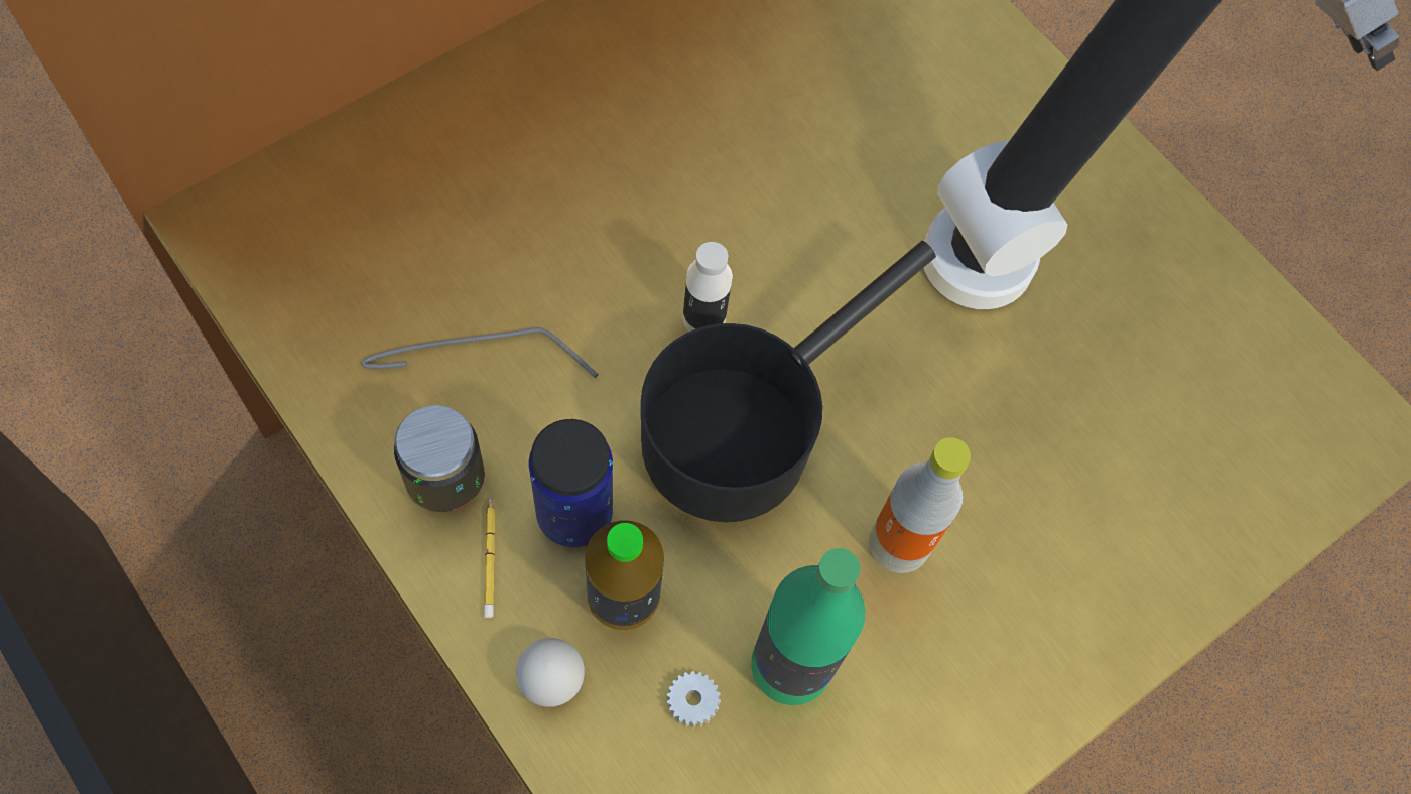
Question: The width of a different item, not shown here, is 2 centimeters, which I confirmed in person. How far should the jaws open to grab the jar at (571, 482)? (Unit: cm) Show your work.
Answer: Distance ≈ 121.1 cm
Edges: (531, 483), (612, 483)
Apparent size = 612 - 531 = 81 px
Focal length ≈ 1400 px
True size = distance × apparent size / focal length = 121.1 × 81 / 1400 = 7.0 cm
